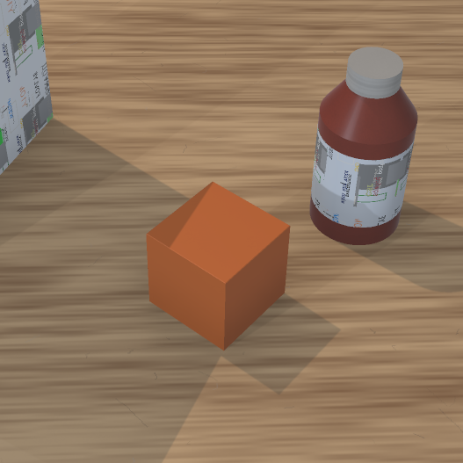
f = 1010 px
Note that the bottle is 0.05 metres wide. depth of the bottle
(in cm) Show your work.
Actual span ~ 5.0 cm (from the question)
Edges: (316, 137), (411, 153)
Span in pixels = sqrt((411 - 316)**2 + (153 - 137)**2) = 96 px
Depth = focal length * actual span / span in pixels = 1010 * 5.0 / 96 = 52.6 cm
